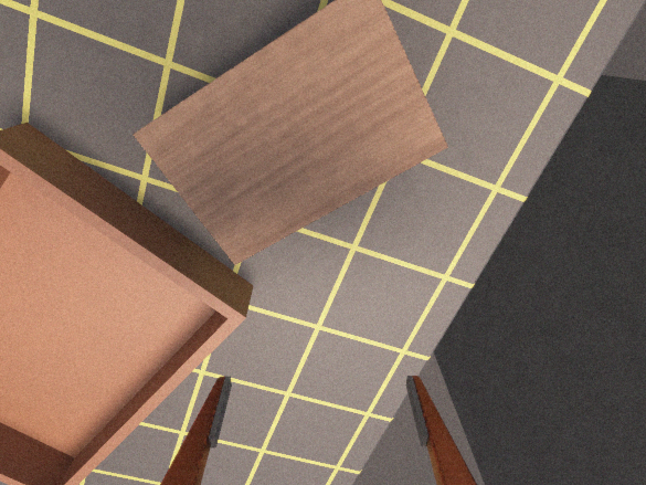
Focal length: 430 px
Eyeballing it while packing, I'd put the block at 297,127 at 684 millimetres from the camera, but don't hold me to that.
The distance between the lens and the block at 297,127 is 158 millimetres.
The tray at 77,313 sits 225 millimetres from the camera.
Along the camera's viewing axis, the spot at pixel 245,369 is 248 millimetres out.
